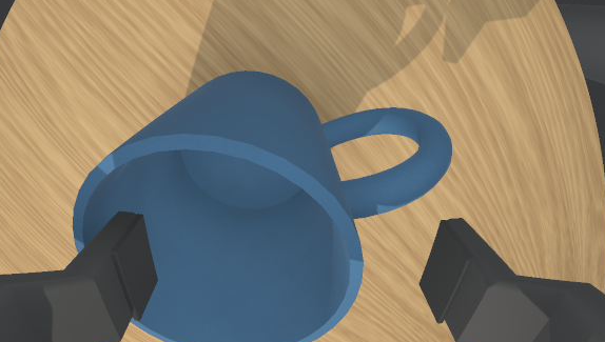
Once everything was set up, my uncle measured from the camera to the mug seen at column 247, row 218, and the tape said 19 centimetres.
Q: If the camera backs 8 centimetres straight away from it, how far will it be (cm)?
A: 27 centimetres
